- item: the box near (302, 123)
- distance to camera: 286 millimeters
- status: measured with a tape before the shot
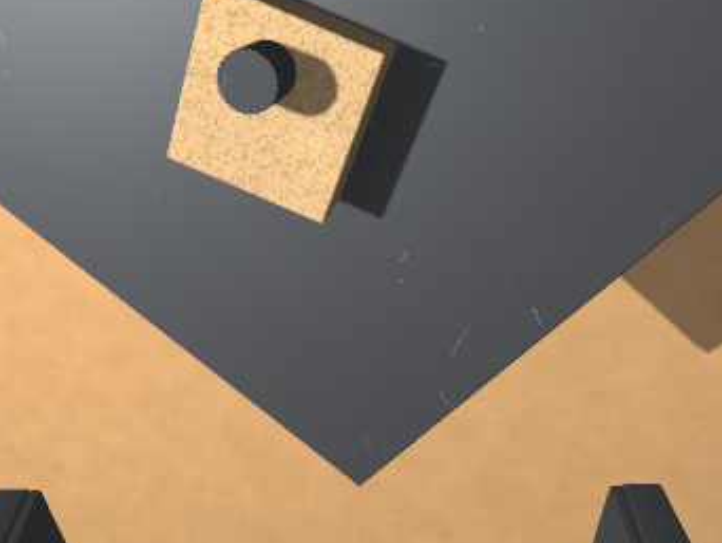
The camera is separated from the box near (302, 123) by 286 millimeters.
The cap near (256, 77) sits 256 millimeters from the camera.
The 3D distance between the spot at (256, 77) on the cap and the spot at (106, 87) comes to 112 millimeters.
